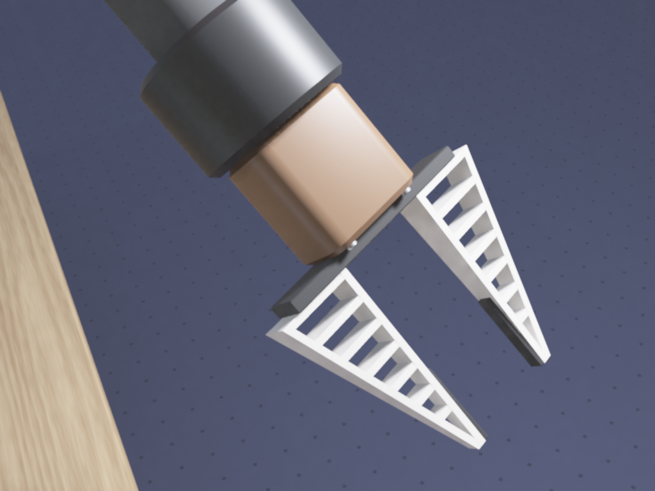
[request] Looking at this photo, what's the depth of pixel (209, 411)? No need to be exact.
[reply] 131 centimetres
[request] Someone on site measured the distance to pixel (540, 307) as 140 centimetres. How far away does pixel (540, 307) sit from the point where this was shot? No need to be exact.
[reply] 140 centimetres
